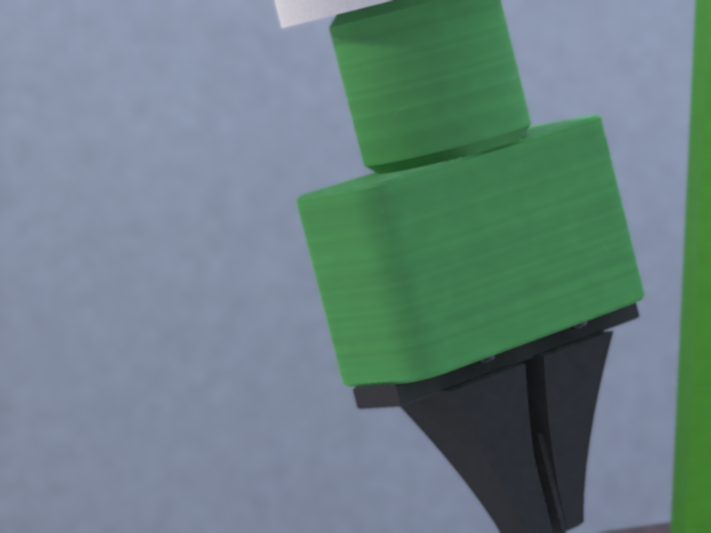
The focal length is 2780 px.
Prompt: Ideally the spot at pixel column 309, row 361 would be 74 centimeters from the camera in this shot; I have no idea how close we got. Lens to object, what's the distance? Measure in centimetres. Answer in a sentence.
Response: The distance between the lens and the spot at pixel column 309, row 361 is 421.1 centimeters.

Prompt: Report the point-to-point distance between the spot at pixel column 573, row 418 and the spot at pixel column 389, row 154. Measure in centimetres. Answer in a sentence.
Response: As the crow flies, the spot at pixel column 573, row 418 to the spot at pixel column 389, row 154 is 9.1 centimeters.

